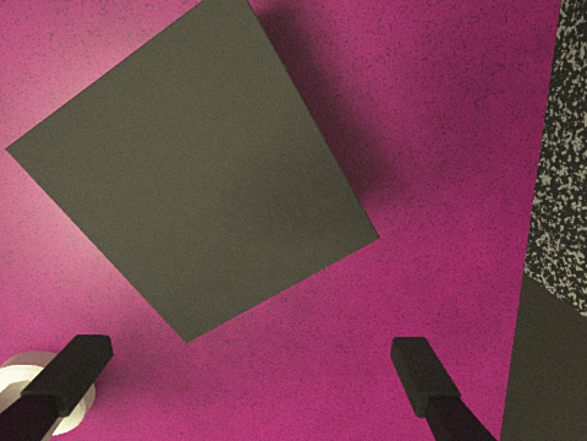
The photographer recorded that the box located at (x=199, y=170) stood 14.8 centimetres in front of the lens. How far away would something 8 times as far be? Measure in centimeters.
118.4
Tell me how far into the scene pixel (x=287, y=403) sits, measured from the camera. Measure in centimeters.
28.4
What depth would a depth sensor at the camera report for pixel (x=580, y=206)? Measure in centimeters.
44.3
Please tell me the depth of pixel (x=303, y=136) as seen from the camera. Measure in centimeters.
14.4
